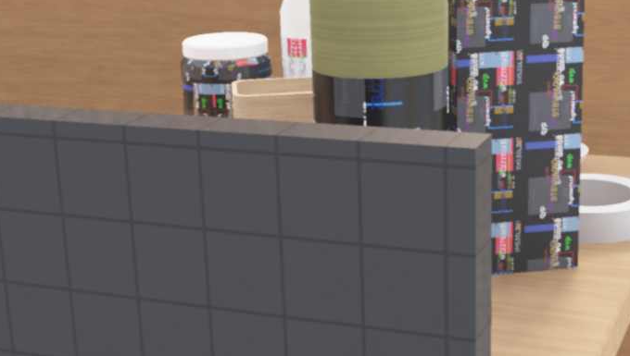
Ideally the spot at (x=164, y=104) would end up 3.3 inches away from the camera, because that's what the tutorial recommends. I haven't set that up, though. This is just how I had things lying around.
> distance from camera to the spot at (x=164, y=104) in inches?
Close to 64.8 inches.
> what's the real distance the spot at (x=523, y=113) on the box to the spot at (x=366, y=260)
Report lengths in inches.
Roughly 16.8 inches in a straight line.
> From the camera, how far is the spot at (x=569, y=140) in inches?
The spot at (x=569, y=140) sits about 32.3 inches away.
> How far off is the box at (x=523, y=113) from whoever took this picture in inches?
Approximately 31.9 inches.
